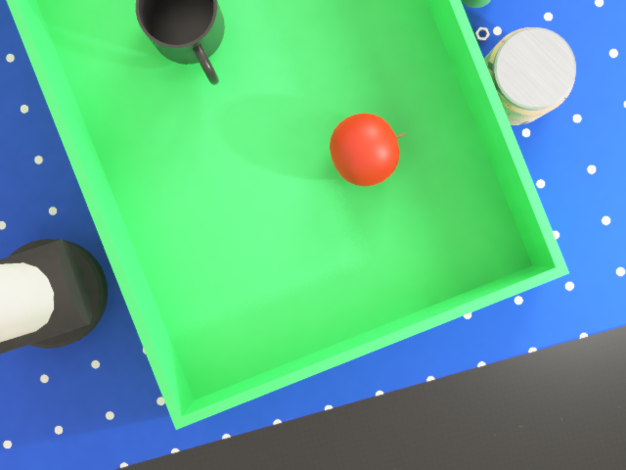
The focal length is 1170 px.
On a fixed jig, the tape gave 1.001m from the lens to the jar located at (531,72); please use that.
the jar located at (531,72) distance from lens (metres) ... 1.001
